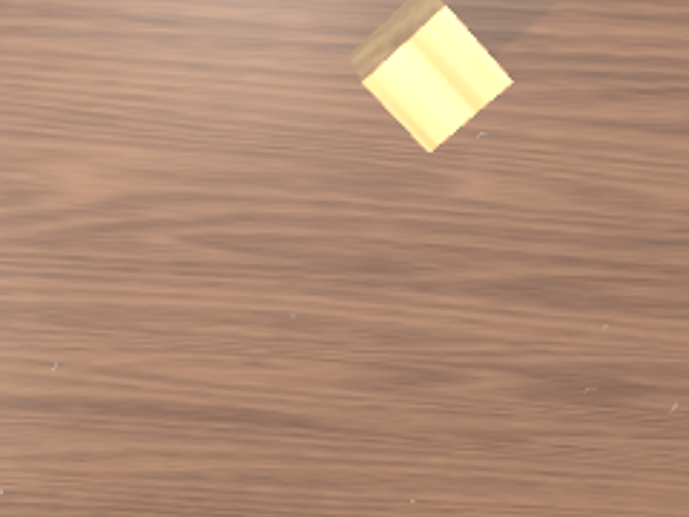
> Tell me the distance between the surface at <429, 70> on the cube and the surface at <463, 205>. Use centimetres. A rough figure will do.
4cm
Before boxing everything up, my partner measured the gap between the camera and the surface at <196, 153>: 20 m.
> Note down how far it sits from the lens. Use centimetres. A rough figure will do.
Roughly 20cm. The 20 m figure must have the wrong number or unit.
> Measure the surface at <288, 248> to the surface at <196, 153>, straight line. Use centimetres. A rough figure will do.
3cm
